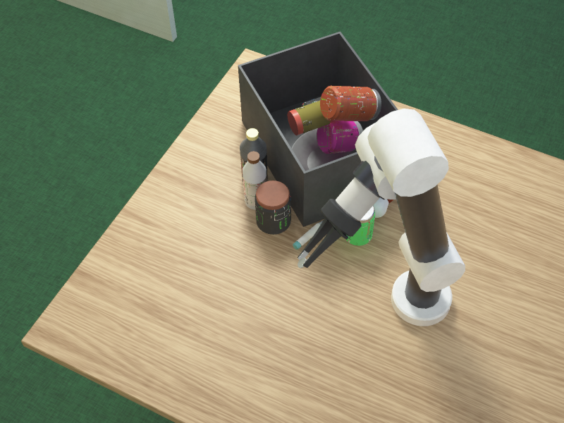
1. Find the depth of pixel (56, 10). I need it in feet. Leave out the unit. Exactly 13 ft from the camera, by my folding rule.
13
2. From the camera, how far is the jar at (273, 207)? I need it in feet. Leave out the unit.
7
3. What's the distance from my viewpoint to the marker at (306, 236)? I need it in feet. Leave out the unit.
7
